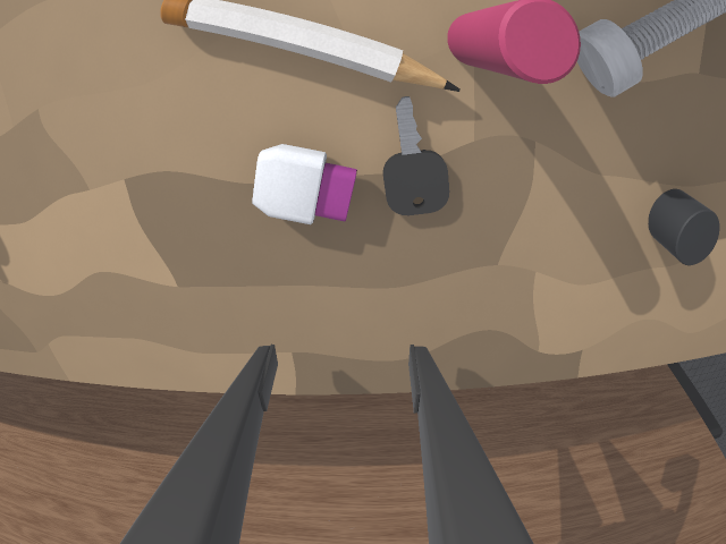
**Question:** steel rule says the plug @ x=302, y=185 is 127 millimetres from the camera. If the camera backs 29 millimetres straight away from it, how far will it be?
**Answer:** 156 millimetres

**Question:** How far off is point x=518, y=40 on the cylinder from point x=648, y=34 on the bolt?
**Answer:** 70 millimetres

